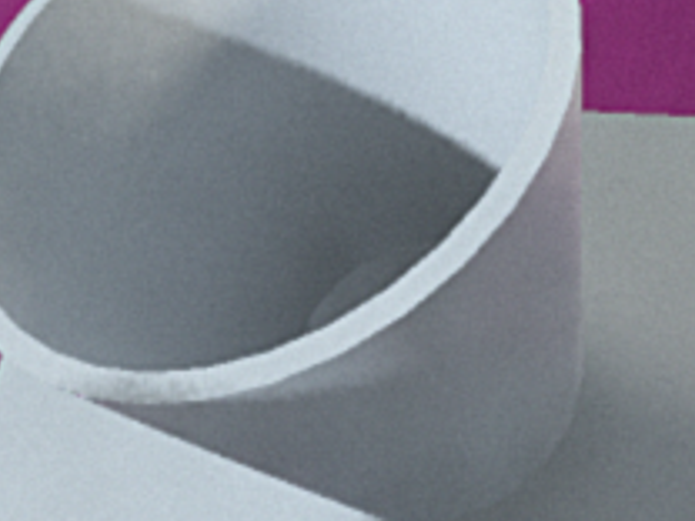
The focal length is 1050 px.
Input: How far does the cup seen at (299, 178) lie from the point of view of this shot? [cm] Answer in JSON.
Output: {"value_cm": 16.7}
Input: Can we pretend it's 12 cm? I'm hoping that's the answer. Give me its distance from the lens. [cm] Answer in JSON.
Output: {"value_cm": 16.7}
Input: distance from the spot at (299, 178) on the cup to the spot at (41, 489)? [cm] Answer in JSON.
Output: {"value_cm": 7.8}
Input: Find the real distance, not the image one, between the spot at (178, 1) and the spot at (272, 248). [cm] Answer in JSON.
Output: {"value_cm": 4.7}
